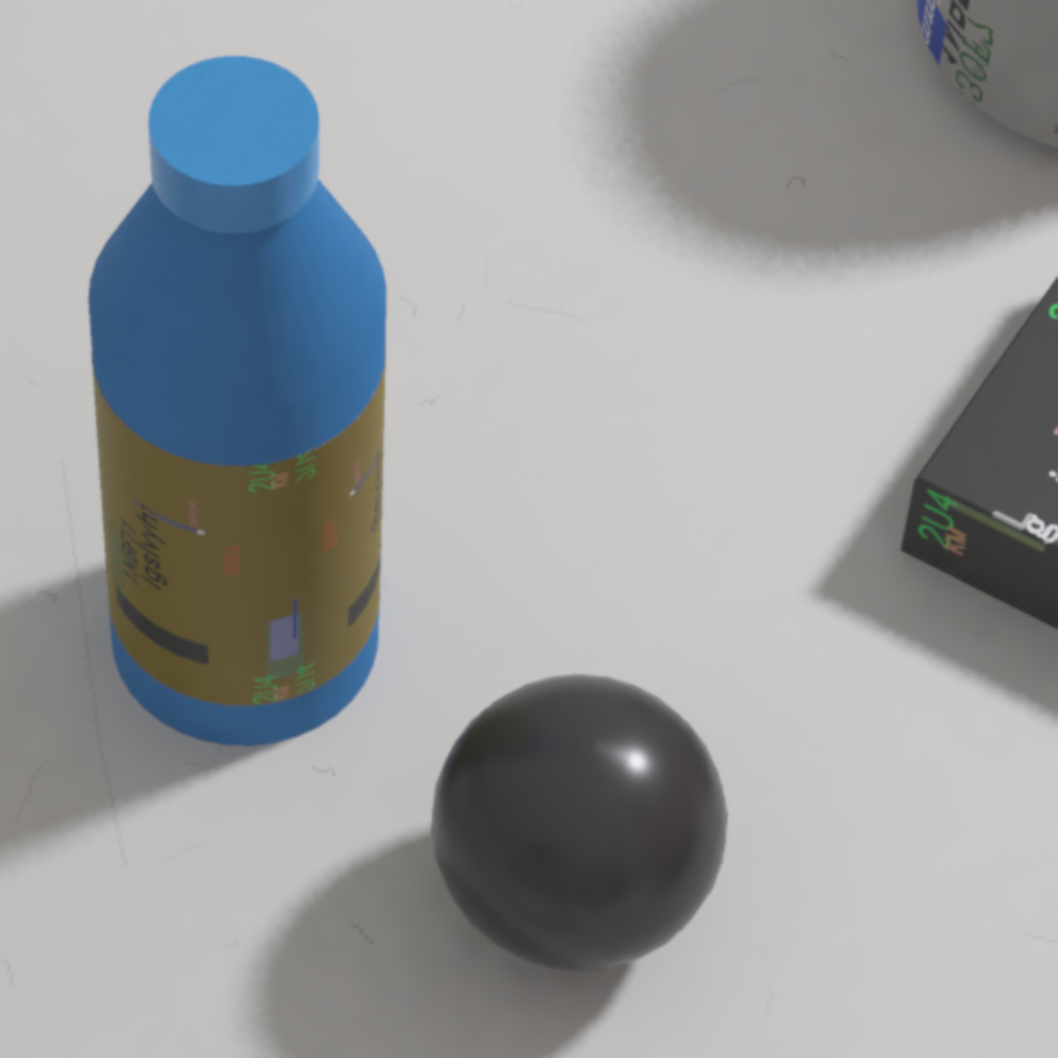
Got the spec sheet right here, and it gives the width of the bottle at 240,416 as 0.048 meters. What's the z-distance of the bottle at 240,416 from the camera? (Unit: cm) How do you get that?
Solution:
Actual size = 4.8 cm (as stated)
Edges: (95, 401), (383, 401)
Size in pixels = 383 - 95 = 288 px
Focal length ≈ 4250 px
Distance from the camera = focal length · actual size / size in pixels = 4250 · 4.8 / 288 = 70.8 cm
